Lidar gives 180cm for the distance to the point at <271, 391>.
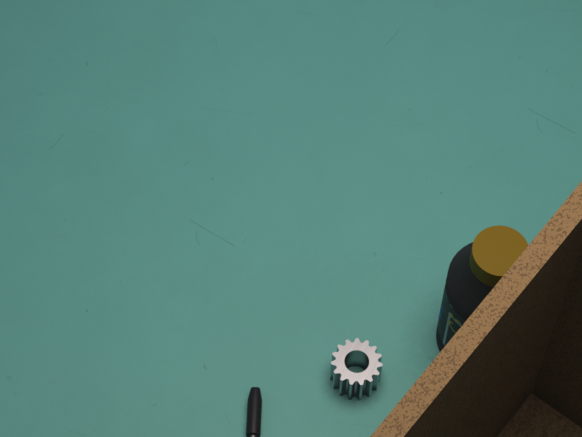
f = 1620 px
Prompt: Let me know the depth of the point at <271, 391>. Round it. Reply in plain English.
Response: The camera is separated from the point at <271, 391> by 180cm.

